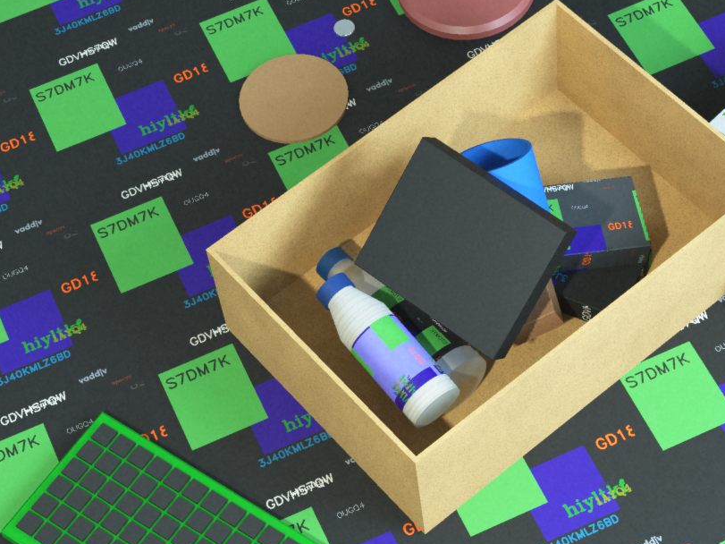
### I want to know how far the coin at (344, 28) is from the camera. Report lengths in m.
1.9 meters

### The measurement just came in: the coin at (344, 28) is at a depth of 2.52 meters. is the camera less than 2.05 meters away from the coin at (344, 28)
nope

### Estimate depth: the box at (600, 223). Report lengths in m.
2.23 meters

